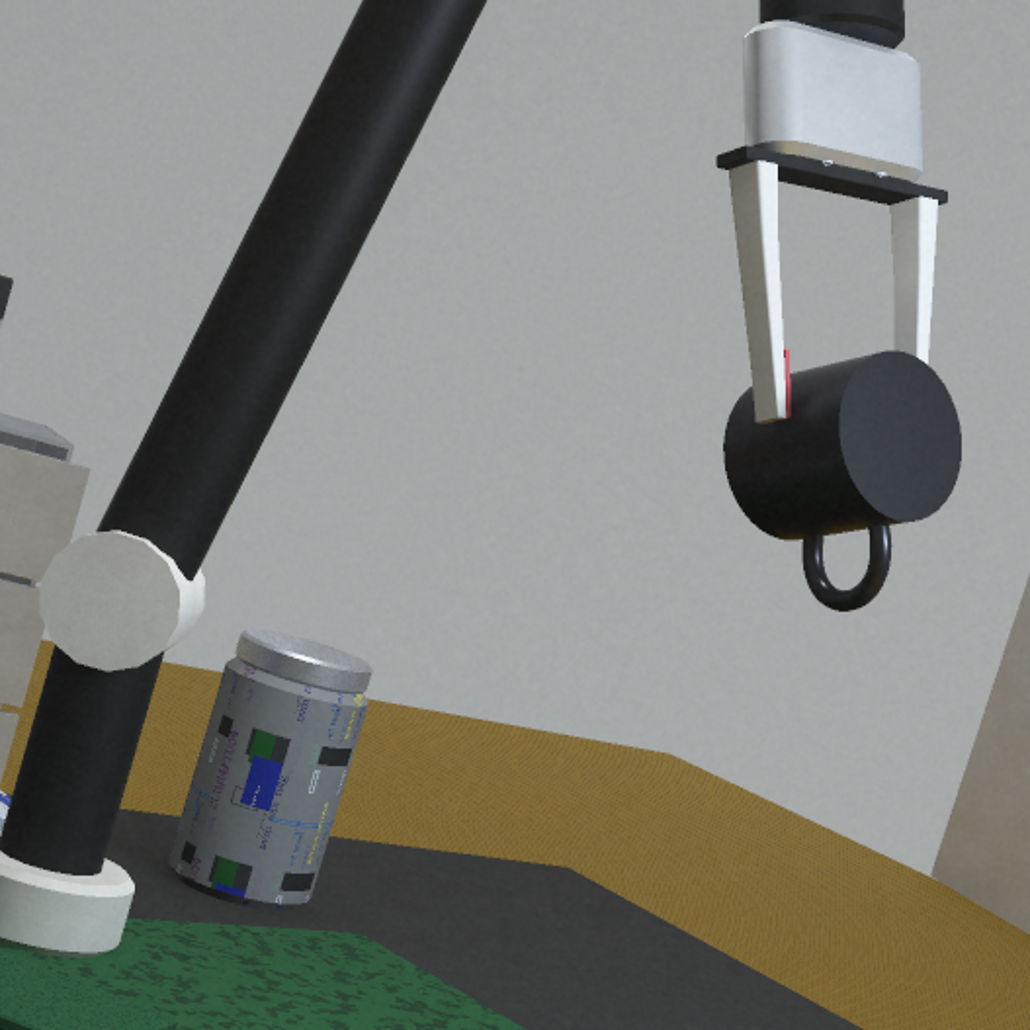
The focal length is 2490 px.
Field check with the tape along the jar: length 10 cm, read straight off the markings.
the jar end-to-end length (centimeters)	10
